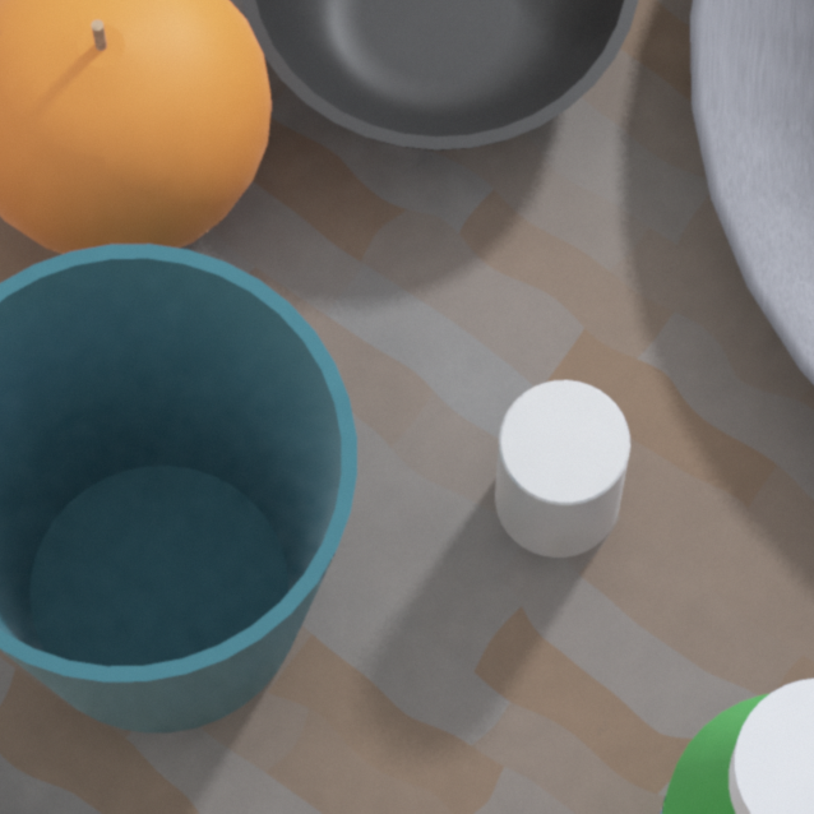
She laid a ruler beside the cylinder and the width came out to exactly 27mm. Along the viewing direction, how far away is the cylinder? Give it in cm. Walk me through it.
True span = 2.7 cm, as given
Opposite edges: (498, 458), (624, 479)
Span in pixels = sqrt((624 - 498)^2 + (479 - 458)^2) = 128 px
Focal length: about 3680 px
Distance from the camera = focal length * true span / span in pixels = 3680 * 2.7 / 128 = 77.6 cm
